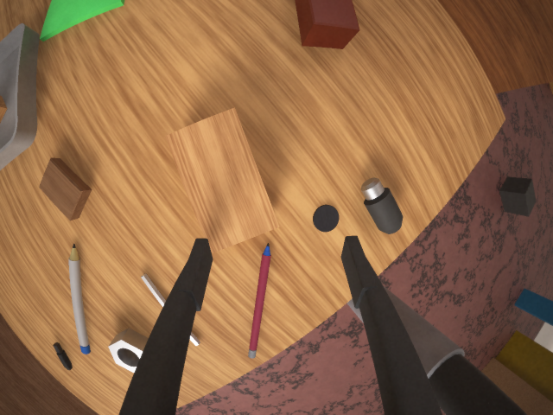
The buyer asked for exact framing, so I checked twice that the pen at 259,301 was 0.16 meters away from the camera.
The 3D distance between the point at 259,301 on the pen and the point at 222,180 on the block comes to 0.09 meters.
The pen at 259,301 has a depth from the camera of 0.16 meters.
